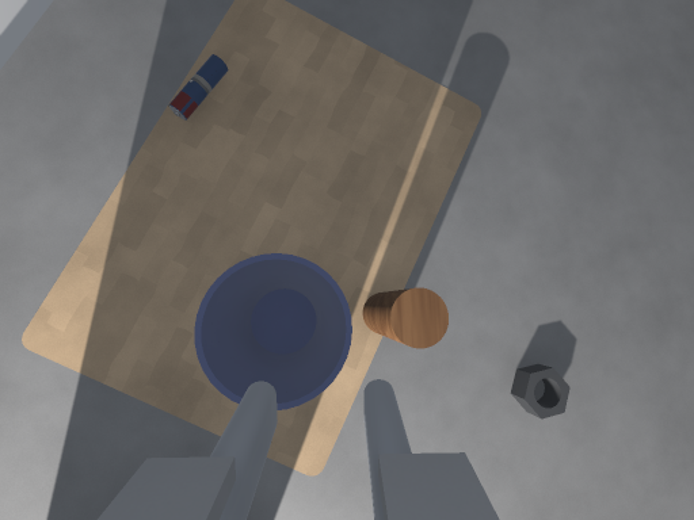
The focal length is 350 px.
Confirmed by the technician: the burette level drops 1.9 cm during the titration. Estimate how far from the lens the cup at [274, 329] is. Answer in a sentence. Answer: The camera sees the cup at [274, 329] at a depth of 24.1 cm.
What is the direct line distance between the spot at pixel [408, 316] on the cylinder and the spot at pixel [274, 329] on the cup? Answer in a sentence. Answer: Measured in 3D, the distance from the spot at pixel [408, 316] on the cylinder to the spot at pixel [274, 329] on the cup is 10.6 cm.
